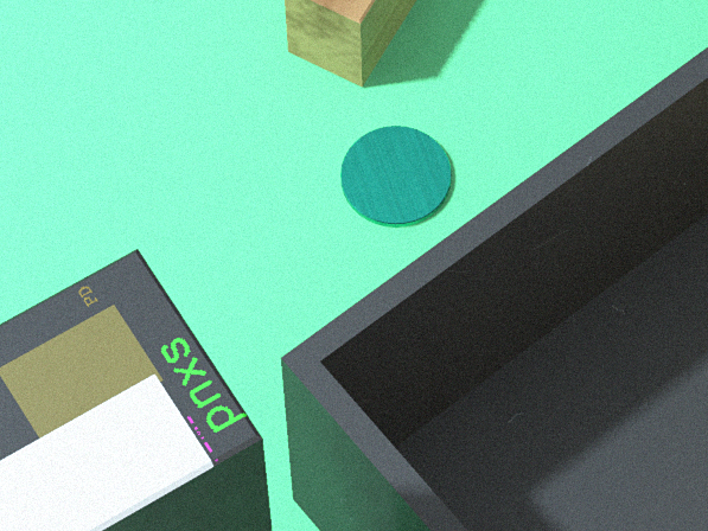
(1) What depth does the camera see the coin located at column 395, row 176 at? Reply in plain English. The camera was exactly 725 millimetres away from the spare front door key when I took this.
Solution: The coin located at column 395, row 176 has a depth from the camera of 768 millimetres.
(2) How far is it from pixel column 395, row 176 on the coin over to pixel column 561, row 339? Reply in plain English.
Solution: Between pixel column 395, row 176 on the coin and pixel column 561, row 339, the distance is 55 millimetres.
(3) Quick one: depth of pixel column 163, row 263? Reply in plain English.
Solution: The camera sees pixel column 163, row 263 at a depth of 762 millimetres.
